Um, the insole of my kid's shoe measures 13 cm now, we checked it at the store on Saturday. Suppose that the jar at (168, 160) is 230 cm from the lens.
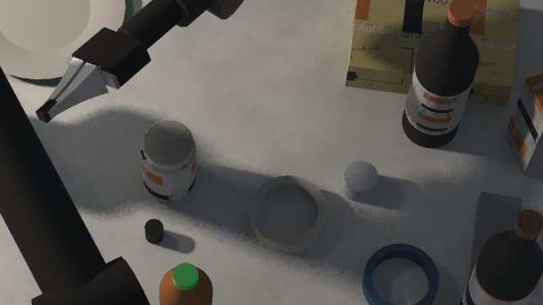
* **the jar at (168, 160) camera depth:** 230 cm
